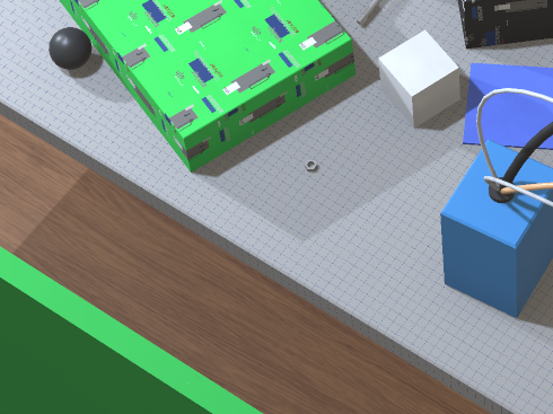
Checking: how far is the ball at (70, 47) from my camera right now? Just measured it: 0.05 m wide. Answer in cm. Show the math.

True size ~ 5.0 cm (given)
Endpoints: (55, 63), (85, 33)
Size in pixels = sqrt((85 - 55)**2 + (63 - 33)**2) = 42 px
Focal length ~ 2370 px
Distance = focal length * true size / size in pixels = 2370 * 5.0 / 42 = 282.1 cm
